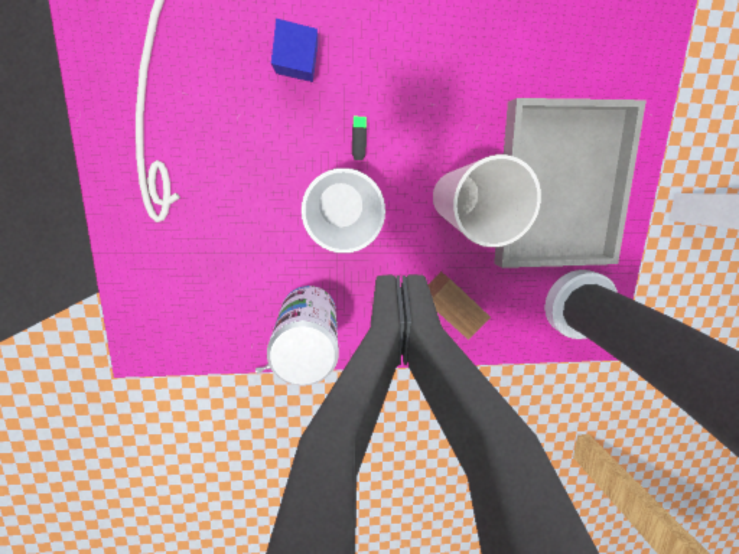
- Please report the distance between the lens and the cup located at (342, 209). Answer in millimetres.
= 431
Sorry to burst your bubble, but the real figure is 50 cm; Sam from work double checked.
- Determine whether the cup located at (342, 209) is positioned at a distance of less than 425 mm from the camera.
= no
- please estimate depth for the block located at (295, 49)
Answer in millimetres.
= 410
